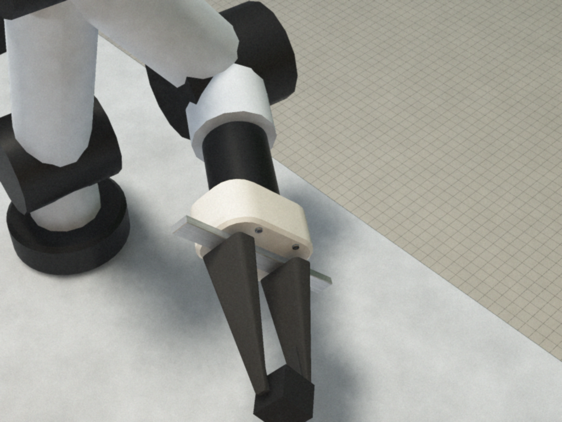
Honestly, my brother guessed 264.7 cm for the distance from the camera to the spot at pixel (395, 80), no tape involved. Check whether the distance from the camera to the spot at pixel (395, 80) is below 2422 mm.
yes
